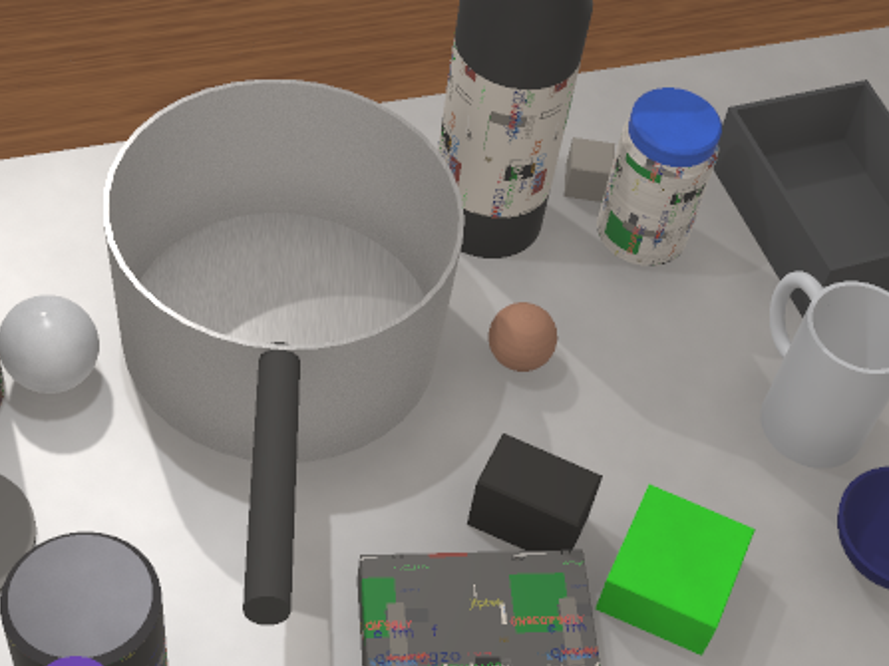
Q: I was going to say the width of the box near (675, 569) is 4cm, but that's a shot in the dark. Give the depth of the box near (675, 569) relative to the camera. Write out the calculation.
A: Real size ≈ 6.4 cm
Opposite edges: (622, 547), (728, 592)
Size in the image = sqrt((728 - 622)^2 + (592 - 547)^2) = 115 px
Focal length ≈ 1590 px
Distance from the camera = focal length * real size / size in the image = 1590 * 6.4 / 115 = 88.5 cm
